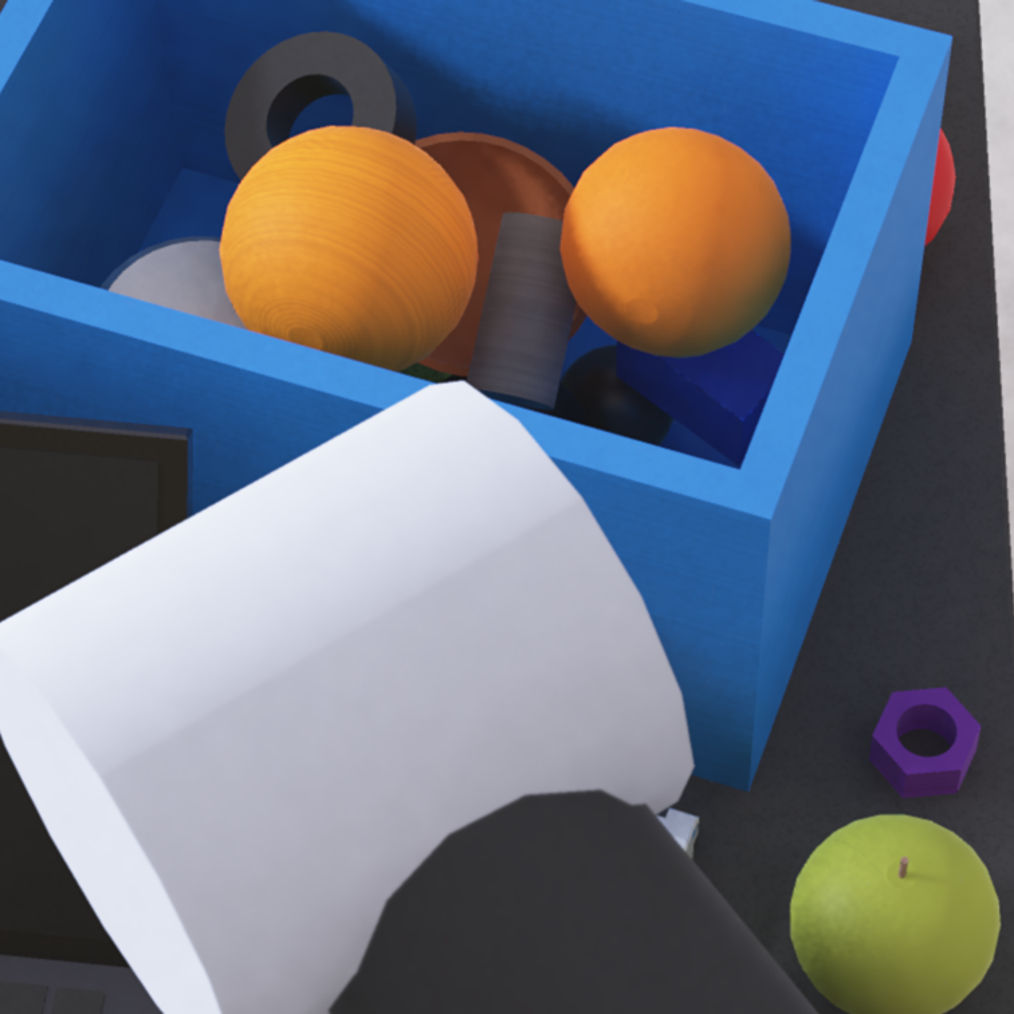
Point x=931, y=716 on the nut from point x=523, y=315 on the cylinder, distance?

7.7 inches

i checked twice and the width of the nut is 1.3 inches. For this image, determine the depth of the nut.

44.5 inches

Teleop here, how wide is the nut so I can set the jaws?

1.3 inches

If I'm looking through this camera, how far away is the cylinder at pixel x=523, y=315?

43.2 inches

